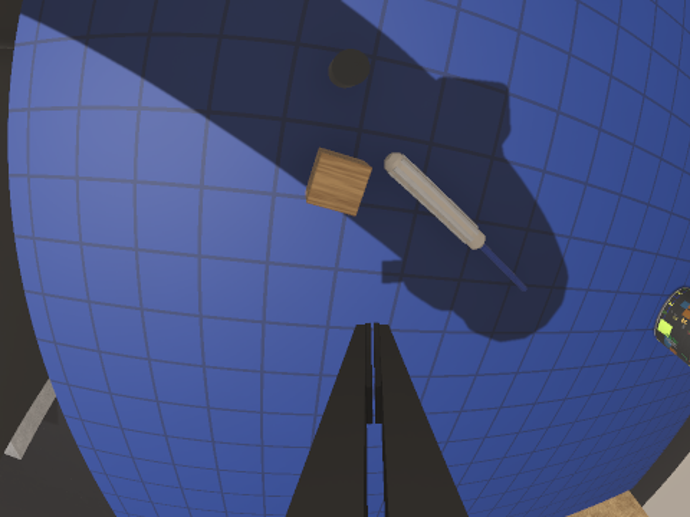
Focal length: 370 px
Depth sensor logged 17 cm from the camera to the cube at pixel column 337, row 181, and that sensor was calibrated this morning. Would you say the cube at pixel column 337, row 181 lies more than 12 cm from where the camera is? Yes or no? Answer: yes
